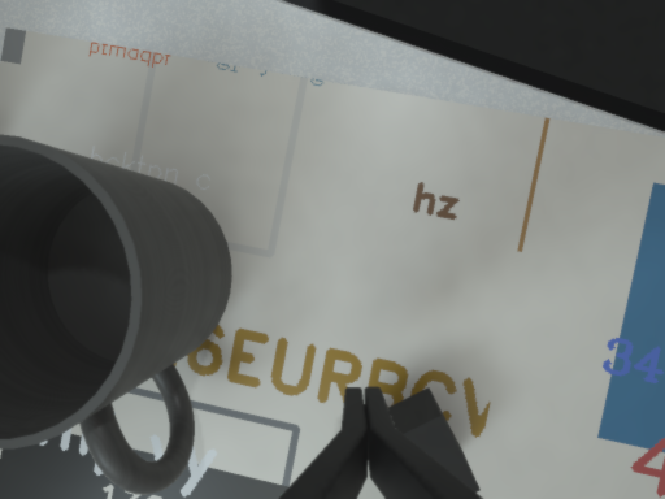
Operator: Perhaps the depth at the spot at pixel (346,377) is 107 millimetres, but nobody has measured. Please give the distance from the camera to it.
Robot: About 195 millimetres
